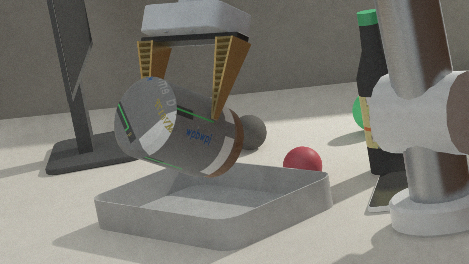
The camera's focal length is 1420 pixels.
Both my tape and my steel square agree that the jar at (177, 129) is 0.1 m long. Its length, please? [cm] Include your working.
Real span ≈ 10.0 cm (from the question)
Answer: 10.0 cm
